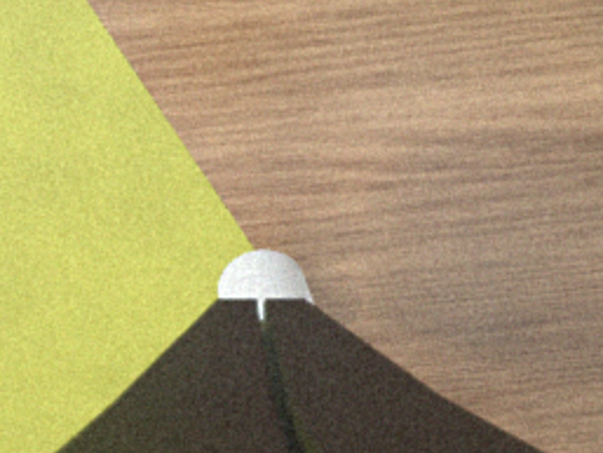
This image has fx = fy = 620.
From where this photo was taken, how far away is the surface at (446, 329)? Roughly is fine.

22 centimetres.

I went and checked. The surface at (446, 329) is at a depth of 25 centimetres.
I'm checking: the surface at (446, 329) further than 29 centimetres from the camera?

No.

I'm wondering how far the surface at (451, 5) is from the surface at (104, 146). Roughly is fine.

11 centimetres.

